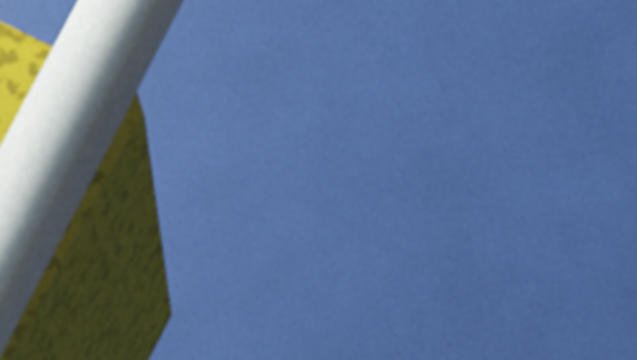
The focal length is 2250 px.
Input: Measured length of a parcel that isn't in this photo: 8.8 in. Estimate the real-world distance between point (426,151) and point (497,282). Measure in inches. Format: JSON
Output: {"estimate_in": 1.6}
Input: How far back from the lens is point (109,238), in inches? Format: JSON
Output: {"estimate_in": 9.2}
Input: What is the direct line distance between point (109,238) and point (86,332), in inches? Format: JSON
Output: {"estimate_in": 0.7}
